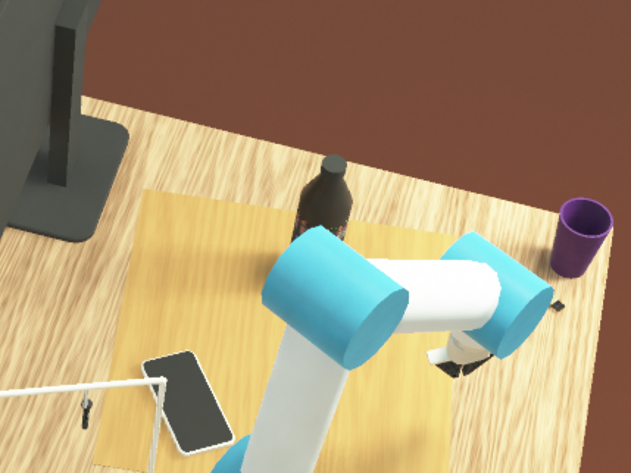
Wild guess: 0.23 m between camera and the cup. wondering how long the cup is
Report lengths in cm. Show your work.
Depth ≈ 230.7 cm
Opposite edges: (557, 274), (594, 202)
Size in the image = √((594 − 557)² + (274 − 202)²) = 81 px
Focal length ≈ 1820 px
Physical size = depth × size in the image / focal length = 230.7 × 81 / 1820 = 10.3 cm
